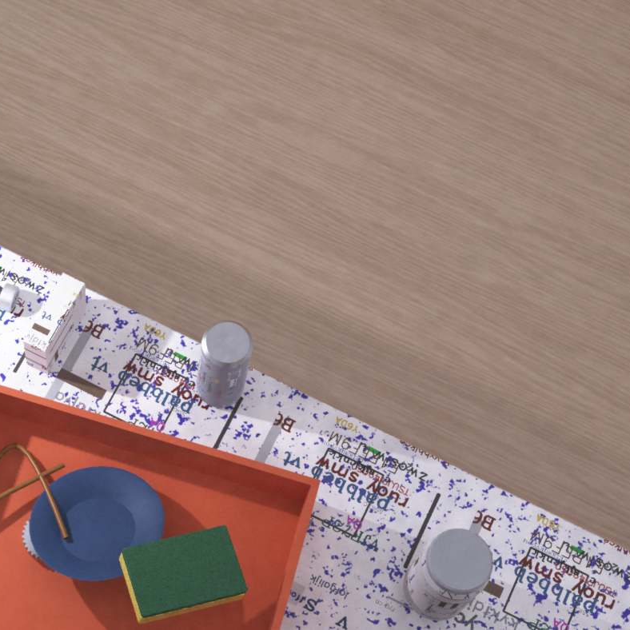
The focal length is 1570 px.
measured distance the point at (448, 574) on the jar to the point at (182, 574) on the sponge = 0.26 m
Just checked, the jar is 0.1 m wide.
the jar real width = 0.1 m
